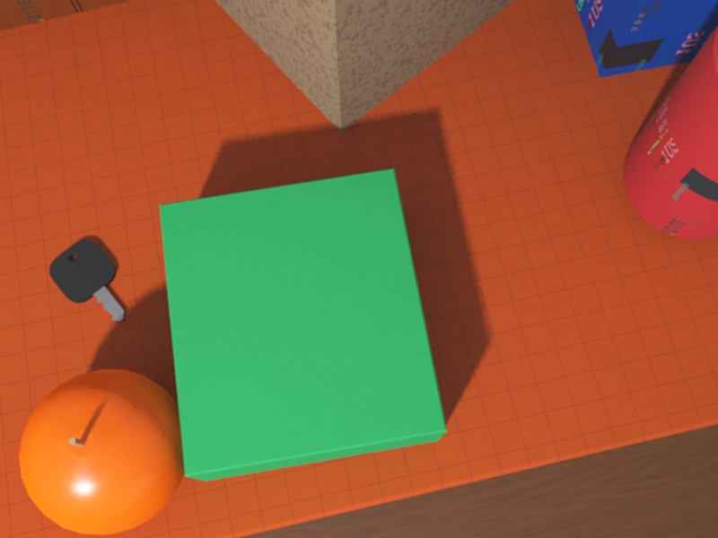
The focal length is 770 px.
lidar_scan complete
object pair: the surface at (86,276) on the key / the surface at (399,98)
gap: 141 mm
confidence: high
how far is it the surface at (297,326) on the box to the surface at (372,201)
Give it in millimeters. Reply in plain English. Straight line: 50 mm.
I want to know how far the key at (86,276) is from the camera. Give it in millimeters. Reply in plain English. 287 mm from the camera.
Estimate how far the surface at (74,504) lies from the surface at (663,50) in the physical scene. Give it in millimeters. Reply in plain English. It comes to 268 mm.
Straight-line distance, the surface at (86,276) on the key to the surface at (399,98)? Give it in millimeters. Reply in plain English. 141 mm, going by the figure you gave.
